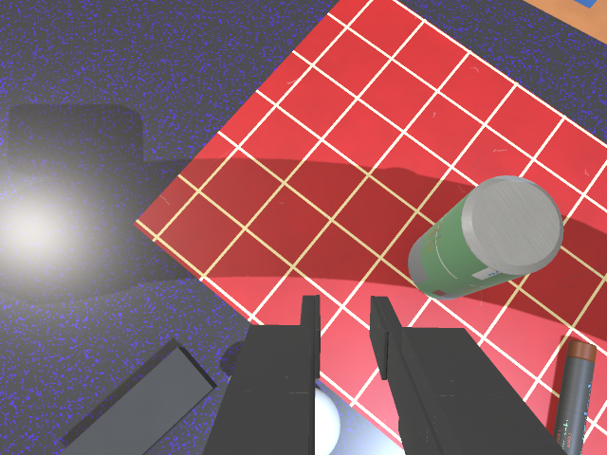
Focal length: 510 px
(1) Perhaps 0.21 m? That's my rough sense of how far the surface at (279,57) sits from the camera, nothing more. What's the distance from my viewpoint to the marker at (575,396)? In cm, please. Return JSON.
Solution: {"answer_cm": 35.2}
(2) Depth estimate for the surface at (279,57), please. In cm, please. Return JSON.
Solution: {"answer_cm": 43}
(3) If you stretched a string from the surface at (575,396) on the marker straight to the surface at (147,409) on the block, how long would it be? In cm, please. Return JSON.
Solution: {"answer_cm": 29.1}
